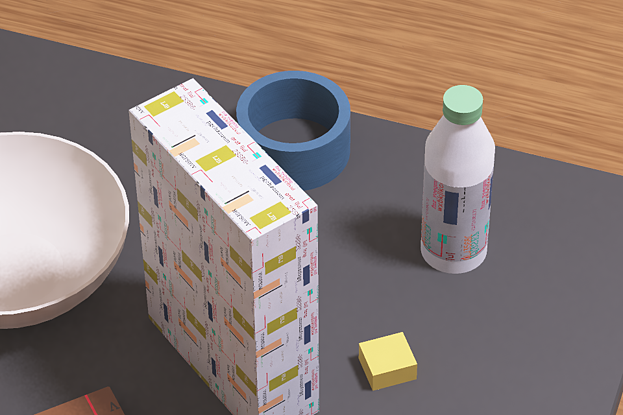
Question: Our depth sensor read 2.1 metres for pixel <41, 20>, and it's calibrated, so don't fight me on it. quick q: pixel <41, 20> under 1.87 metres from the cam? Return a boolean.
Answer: False

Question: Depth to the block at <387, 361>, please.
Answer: It's 1.22 metres away.

